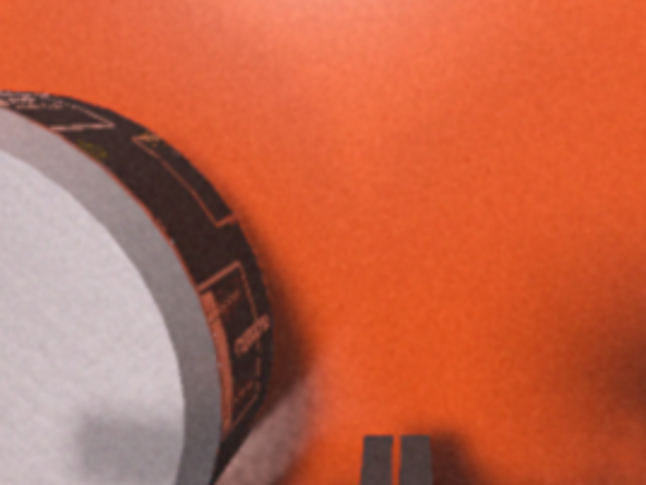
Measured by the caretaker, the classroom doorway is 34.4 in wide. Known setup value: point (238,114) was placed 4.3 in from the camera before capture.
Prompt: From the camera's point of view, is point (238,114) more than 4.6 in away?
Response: no

